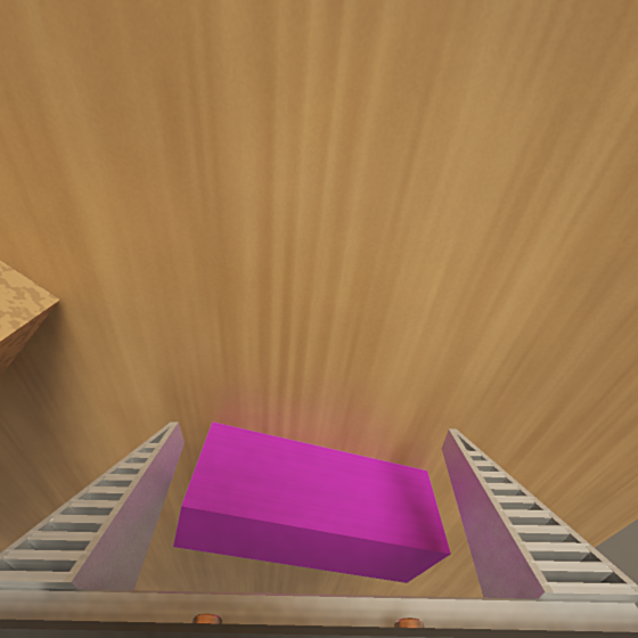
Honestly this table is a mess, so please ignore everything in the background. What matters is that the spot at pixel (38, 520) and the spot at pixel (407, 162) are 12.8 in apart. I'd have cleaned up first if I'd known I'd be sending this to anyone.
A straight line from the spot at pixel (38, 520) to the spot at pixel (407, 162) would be 12.8 in long.
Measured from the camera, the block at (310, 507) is 5.4 in away.
